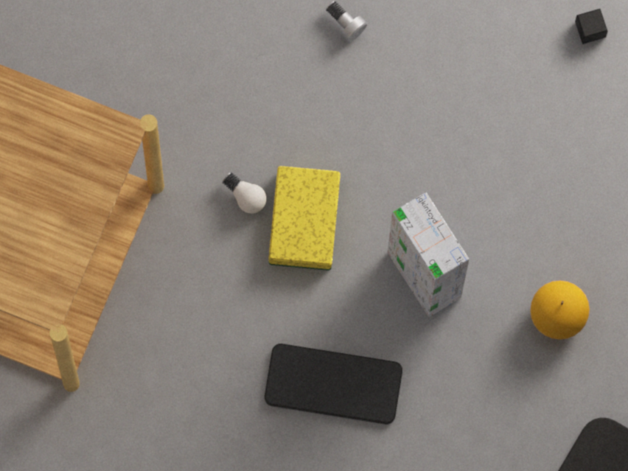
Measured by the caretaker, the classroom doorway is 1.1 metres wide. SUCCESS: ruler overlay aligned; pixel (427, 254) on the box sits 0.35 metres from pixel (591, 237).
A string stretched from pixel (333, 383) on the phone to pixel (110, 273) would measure 0.36 metres.
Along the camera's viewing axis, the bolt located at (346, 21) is 5.52 metres out.
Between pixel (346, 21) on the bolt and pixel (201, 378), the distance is 0.56 metres.
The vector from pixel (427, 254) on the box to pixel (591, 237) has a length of 0.35 metres.
